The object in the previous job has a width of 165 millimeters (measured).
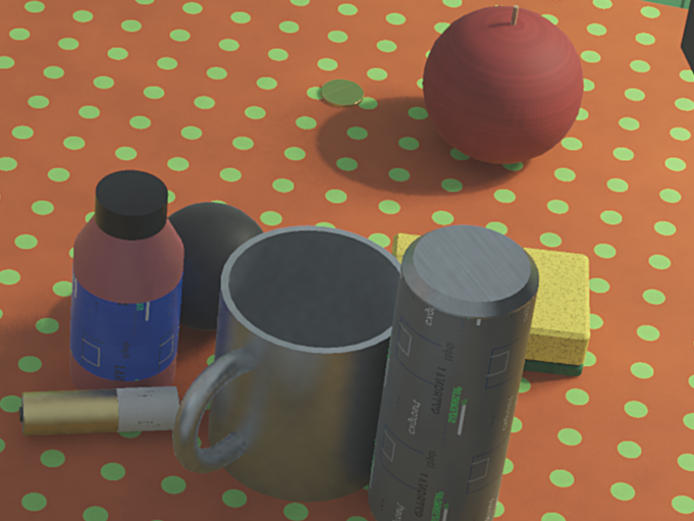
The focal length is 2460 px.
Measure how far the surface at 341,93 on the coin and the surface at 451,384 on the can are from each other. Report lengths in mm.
324 millimeters

